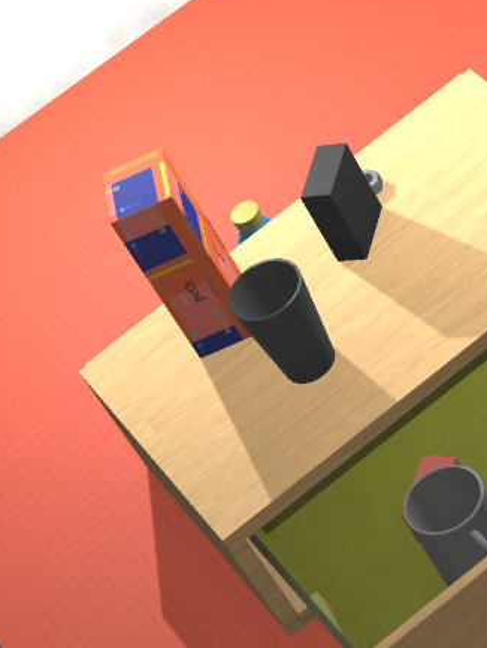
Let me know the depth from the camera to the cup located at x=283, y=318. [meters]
approximately 2.48 m
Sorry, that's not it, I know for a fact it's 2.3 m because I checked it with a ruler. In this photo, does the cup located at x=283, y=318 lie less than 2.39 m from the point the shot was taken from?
yes
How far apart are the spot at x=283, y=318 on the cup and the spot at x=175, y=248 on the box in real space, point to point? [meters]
approximately 0.12 m
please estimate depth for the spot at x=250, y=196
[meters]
approximately 2.78 m
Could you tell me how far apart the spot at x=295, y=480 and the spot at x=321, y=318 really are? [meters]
approximately 0.18 m
